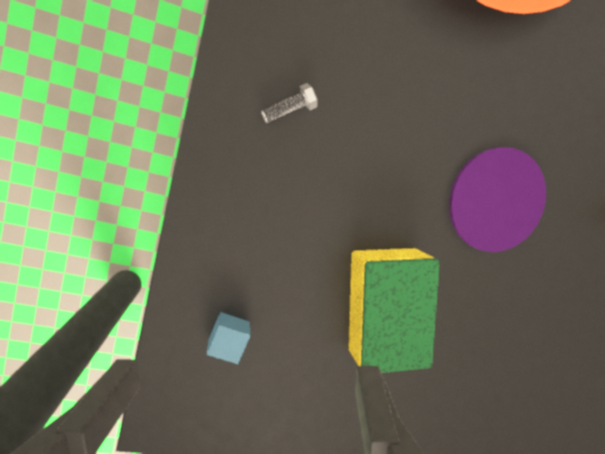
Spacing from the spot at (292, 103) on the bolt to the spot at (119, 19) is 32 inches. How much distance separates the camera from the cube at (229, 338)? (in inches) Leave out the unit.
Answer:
8.6
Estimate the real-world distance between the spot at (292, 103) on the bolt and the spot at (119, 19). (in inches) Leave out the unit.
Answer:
32
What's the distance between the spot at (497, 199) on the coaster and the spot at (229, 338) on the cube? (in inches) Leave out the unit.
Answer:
7.7
